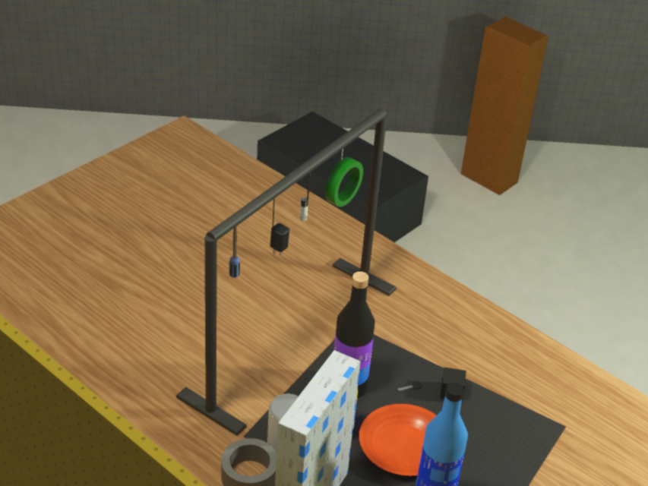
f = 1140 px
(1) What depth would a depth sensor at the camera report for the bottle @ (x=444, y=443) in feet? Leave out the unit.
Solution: 6.6
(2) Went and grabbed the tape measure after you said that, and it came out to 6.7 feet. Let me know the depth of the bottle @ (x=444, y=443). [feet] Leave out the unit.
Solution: 6.7
